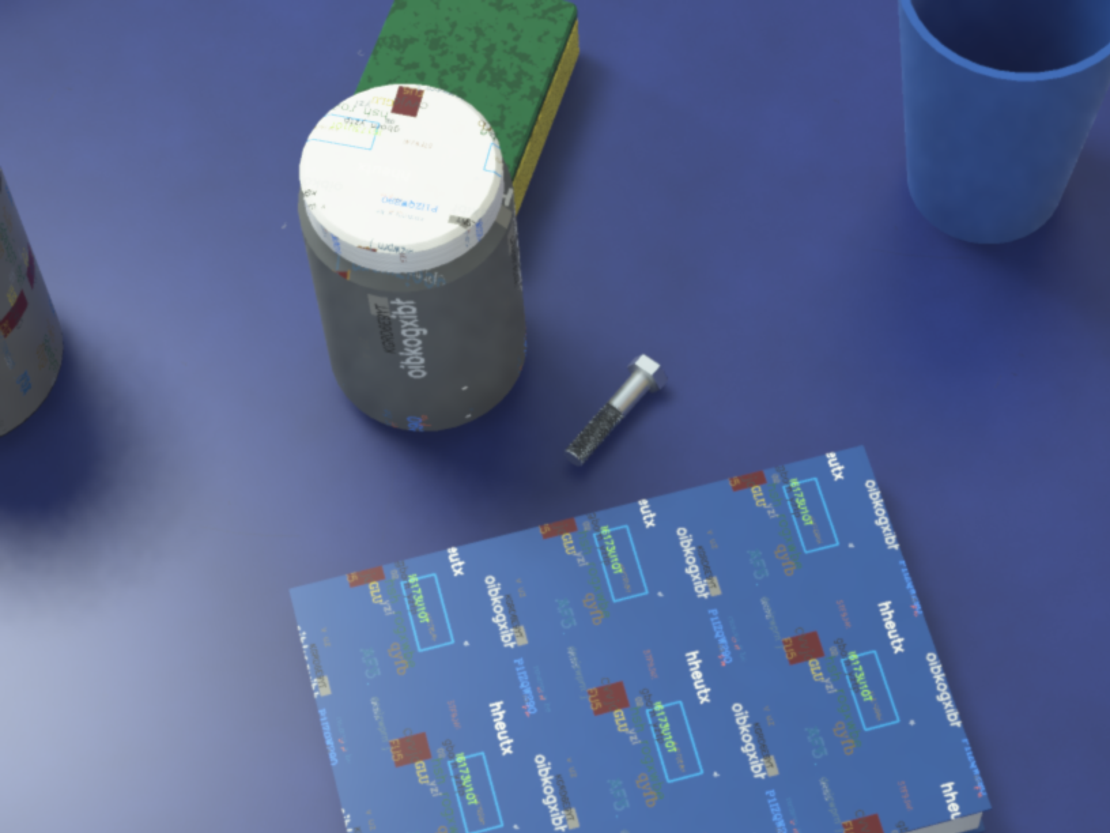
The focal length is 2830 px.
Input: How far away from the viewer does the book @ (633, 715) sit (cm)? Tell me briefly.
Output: Relative to the camera, the book @ (633, 715) sits at a depth of 89 centimetres.
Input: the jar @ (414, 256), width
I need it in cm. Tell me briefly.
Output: The jar @ (414, 256) has a width of 6.6 centimetres.
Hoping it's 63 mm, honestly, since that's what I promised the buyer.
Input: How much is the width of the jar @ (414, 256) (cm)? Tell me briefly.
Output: Edge to edge, the jar @ (414, 256) spans 6.6 centimetres.
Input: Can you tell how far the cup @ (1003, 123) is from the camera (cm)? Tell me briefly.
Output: The depth of the cup @ (1003, 123) is 91.1 centimetres.
